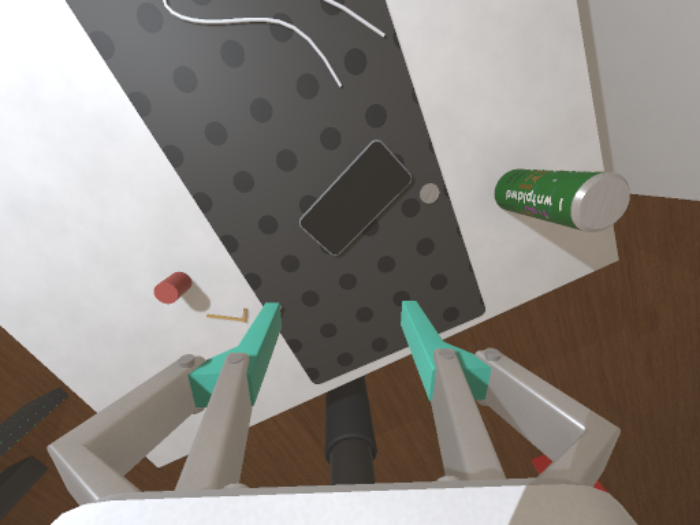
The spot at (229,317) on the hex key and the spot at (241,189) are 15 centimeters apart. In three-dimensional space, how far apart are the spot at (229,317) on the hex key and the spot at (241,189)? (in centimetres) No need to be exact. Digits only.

15

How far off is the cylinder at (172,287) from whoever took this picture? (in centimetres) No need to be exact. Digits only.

29

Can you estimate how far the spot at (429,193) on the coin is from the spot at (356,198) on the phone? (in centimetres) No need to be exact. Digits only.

8

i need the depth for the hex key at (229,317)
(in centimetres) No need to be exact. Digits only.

33

